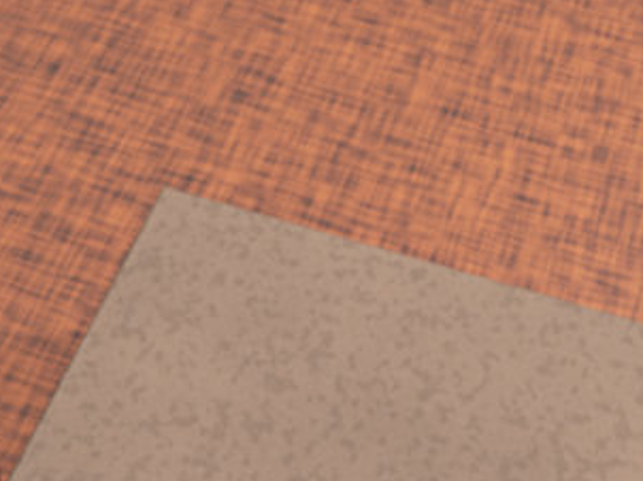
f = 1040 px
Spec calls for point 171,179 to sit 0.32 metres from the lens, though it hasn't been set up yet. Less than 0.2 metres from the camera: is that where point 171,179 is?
Nope.
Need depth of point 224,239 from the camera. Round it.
0.23 metres, roughly.
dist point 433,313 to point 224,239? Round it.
Roughly 0.05 metres.
